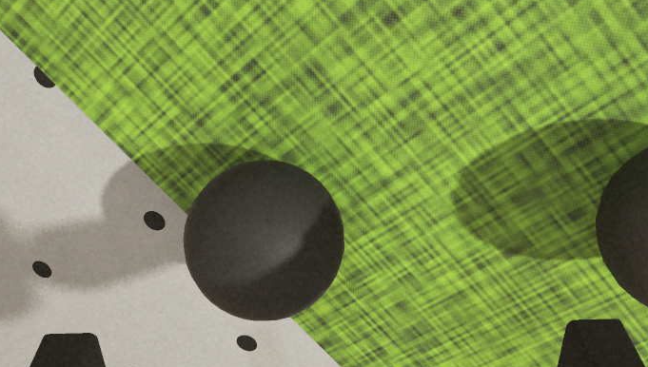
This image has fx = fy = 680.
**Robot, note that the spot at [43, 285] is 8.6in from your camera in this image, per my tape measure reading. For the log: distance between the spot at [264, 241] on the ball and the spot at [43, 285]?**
about 4.3in

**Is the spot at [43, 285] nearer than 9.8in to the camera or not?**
yes

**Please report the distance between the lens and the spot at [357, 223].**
about 7in

